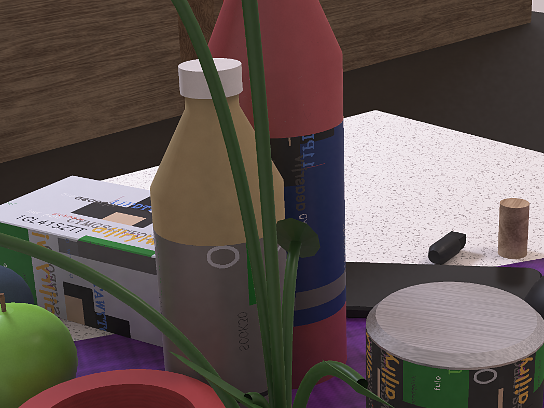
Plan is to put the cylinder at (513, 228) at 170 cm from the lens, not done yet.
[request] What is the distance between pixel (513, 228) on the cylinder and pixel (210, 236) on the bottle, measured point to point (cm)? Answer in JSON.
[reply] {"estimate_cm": 33}
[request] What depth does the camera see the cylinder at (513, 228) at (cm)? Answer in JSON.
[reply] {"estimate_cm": 73.3}
